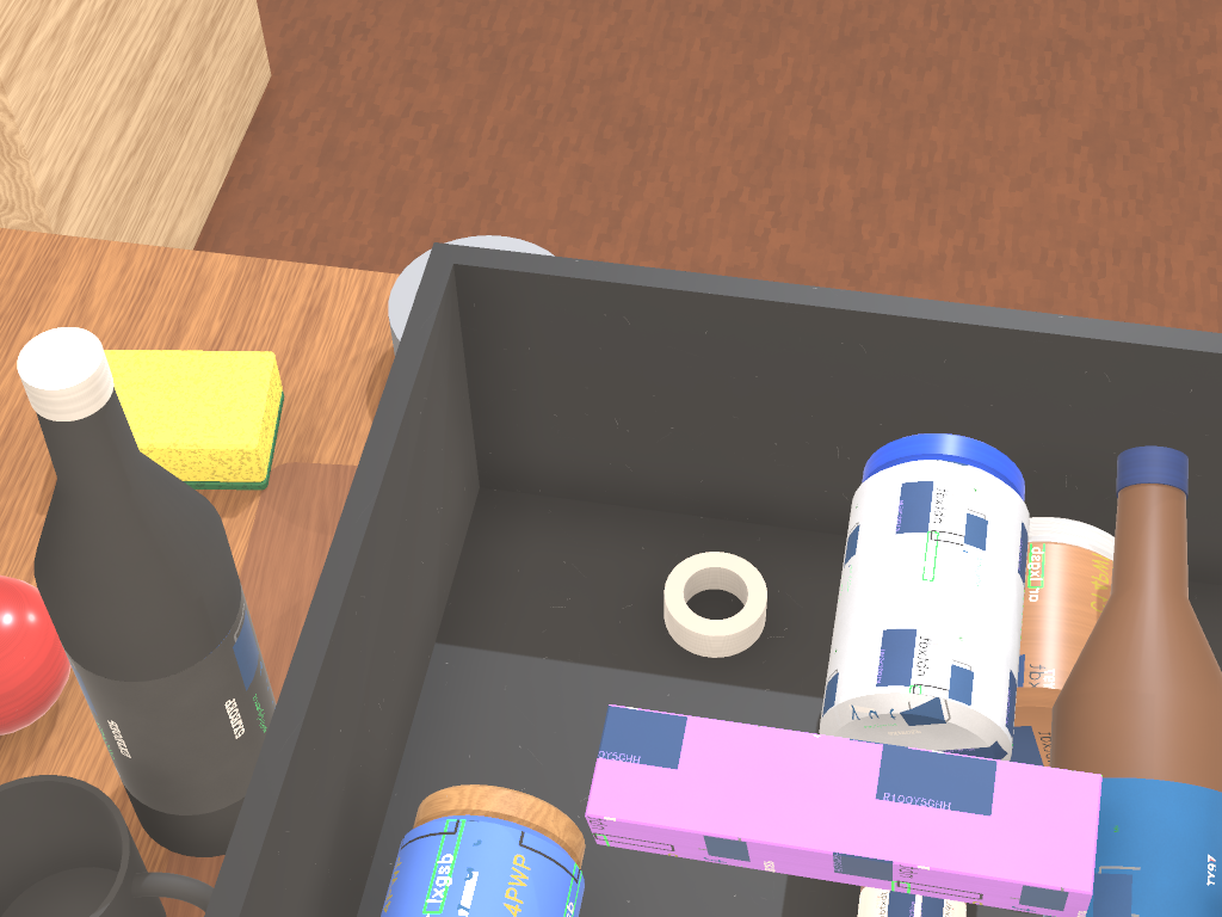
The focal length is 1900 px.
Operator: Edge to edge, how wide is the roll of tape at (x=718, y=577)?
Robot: It's about 2 inches across.
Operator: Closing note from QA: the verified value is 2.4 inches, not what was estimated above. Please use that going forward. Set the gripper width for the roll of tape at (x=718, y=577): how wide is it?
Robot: 2.4 inches wide.
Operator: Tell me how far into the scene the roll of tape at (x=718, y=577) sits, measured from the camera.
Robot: Depth: 46.1 inches.
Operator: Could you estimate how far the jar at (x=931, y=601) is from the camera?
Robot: That's 37.7 inches.
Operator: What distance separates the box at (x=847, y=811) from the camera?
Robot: 34.7 inches.
